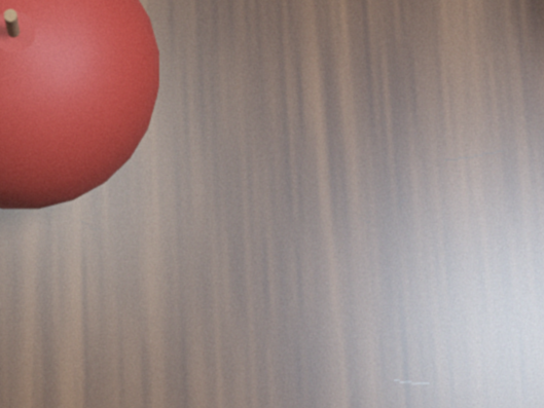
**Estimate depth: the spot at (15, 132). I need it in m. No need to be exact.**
0.25

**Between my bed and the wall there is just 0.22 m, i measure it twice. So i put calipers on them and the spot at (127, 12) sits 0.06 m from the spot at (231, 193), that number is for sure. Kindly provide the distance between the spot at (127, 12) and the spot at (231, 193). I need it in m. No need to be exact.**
0.06

